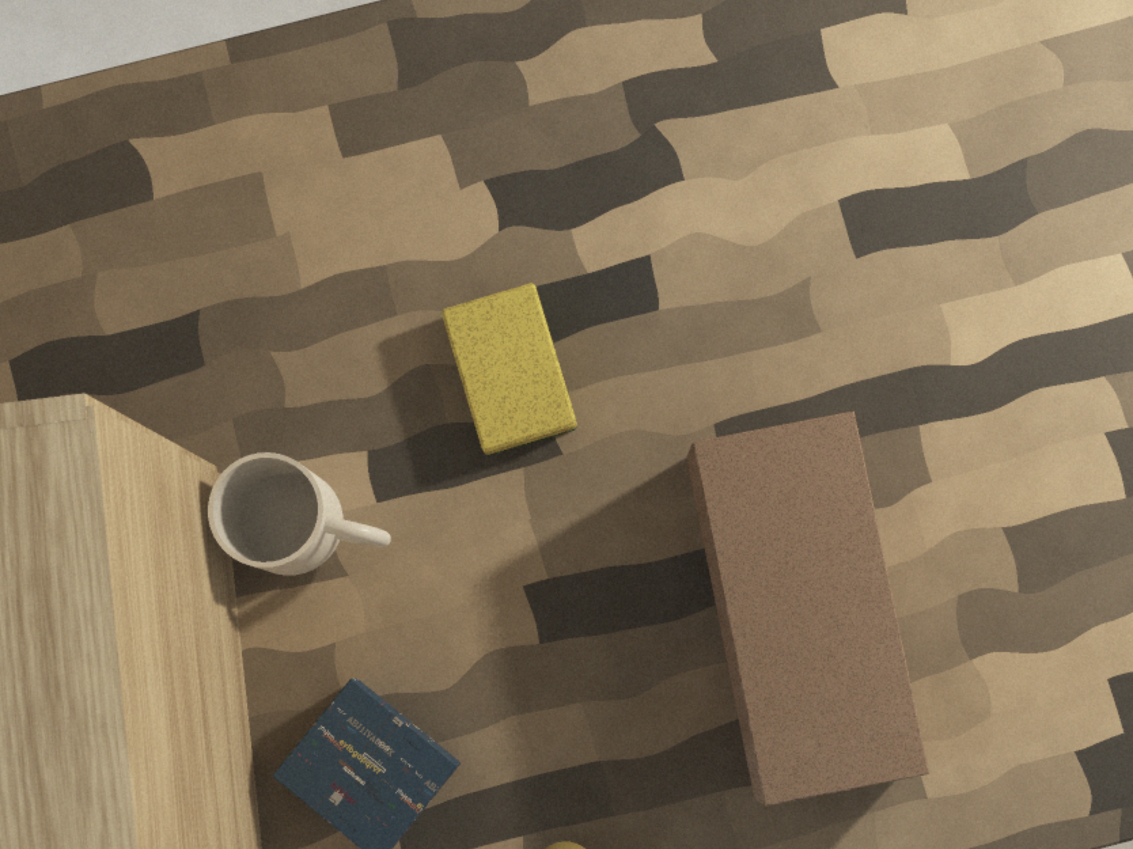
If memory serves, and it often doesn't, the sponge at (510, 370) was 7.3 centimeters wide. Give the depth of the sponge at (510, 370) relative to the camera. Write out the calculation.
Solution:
Actual span ≈ 6.1 cm
Endpoints: (462, 383), (556, 355)
Span in pixels = √((556 − 462)² + (383 − 355)²) = 98 px
Focal length ≈ 1840 px
Depth = focal length × actual span / span in pixels = 1840 × 6.1 / 98 = 114.5 cm
